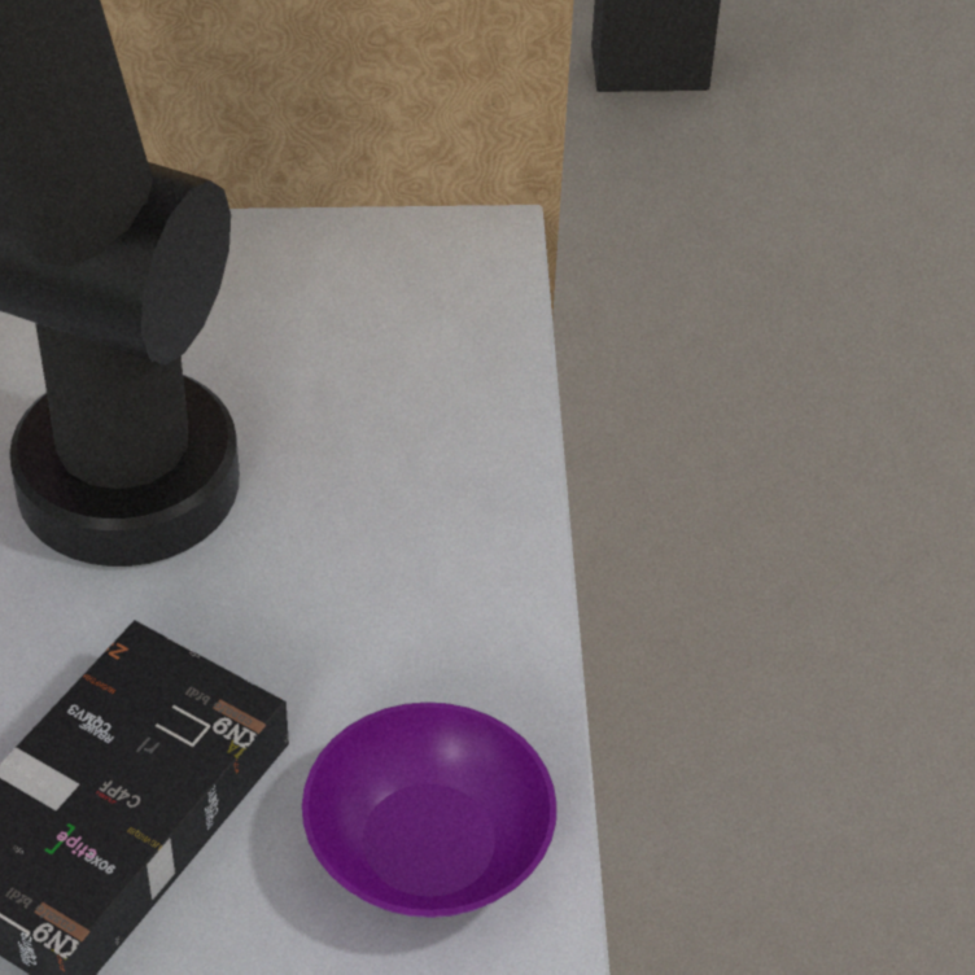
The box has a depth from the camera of 983 mm.
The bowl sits 1017 mm from the camera.
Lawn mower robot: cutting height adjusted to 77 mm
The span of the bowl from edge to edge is 110 mm.
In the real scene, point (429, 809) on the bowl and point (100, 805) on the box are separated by 147 mm, point to point.
